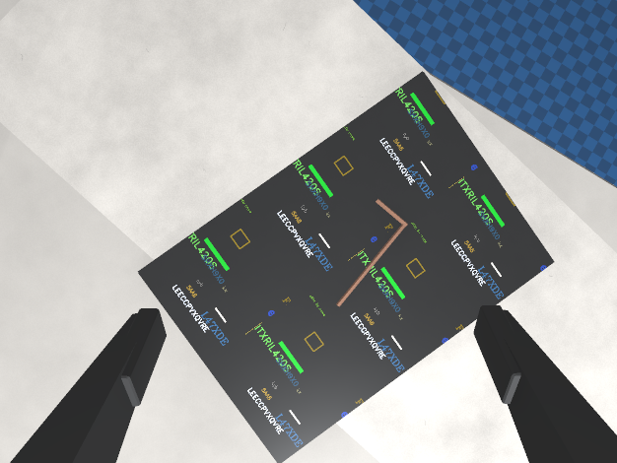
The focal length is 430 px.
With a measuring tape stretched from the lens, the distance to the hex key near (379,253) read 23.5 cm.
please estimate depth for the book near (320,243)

23.6 cm.

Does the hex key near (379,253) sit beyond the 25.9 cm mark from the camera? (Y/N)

N.

